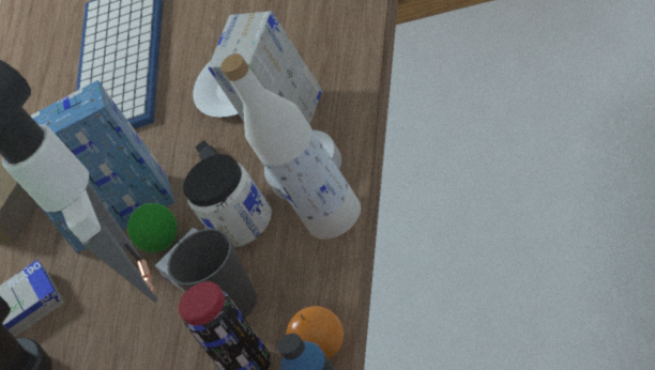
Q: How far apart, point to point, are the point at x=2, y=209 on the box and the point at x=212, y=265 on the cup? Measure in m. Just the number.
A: 0.4
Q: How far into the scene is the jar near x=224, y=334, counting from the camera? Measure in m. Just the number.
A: 3
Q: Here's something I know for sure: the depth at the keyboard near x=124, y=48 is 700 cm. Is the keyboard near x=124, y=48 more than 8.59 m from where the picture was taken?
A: No.
